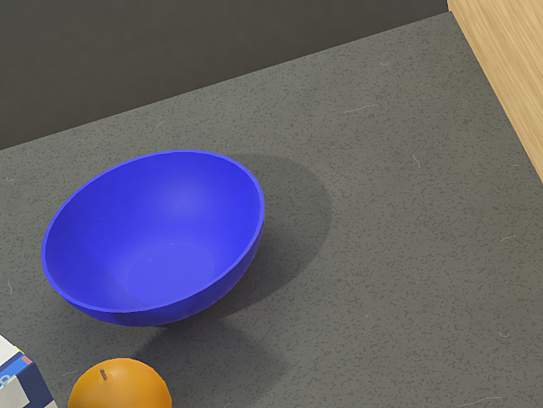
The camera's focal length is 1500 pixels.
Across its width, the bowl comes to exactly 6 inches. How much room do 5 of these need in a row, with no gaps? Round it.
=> 30 inches.
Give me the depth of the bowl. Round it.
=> Approximately 42 inches.
